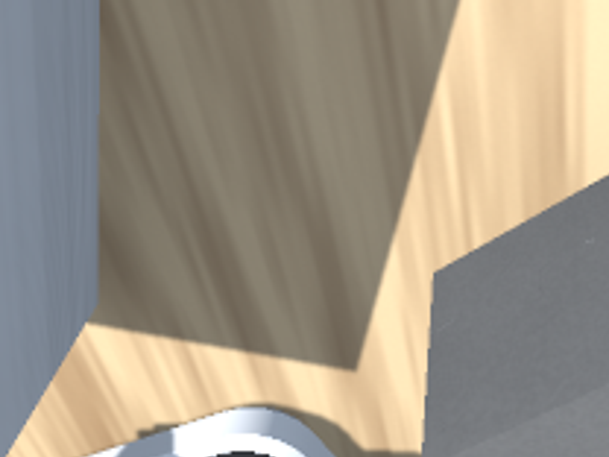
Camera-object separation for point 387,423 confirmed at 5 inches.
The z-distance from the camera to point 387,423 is 5 inches.
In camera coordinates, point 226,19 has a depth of 3 inches.
